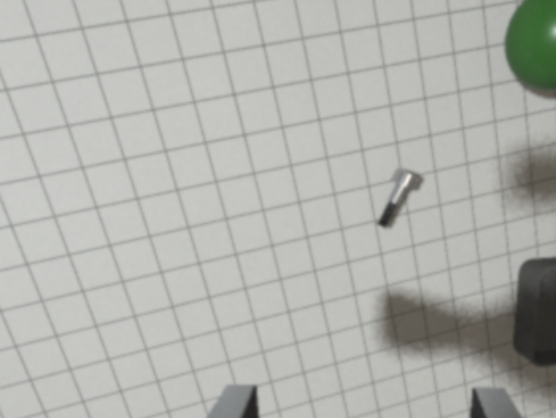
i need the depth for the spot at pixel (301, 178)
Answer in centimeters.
27.7 centimetres from the camera.
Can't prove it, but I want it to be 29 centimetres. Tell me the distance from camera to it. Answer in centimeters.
About 27.7 centimetres.
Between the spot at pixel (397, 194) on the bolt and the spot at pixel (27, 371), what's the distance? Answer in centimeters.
Around 24.1 centimetres.
